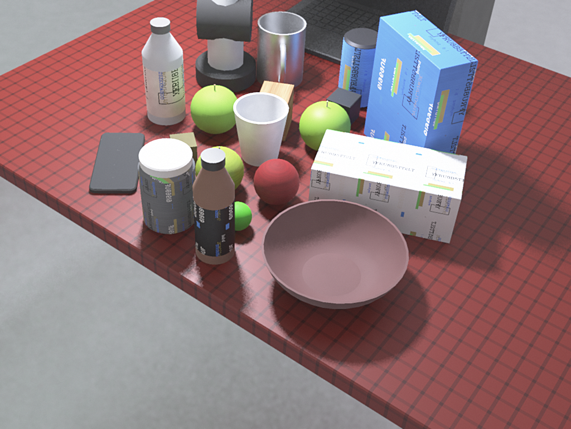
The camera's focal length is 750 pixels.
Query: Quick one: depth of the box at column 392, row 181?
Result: approximately 40.1 inches
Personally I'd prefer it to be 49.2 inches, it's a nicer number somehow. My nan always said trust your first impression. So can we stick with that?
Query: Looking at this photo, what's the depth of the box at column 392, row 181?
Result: approximately 40.1 inches
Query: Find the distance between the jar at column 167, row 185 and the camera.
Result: approximately 38.4 inches
